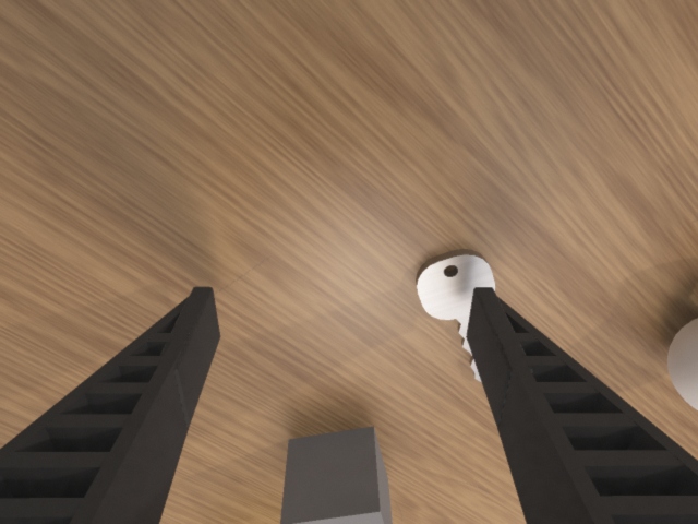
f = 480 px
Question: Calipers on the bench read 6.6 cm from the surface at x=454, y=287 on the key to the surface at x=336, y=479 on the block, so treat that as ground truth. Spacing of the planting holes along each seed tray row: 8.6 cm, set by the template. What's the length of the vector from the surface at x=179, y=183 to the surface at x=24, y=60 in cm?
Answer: 3.6

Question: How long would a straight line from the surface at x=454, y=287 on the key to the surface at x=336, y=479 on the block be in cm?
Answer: 6.6

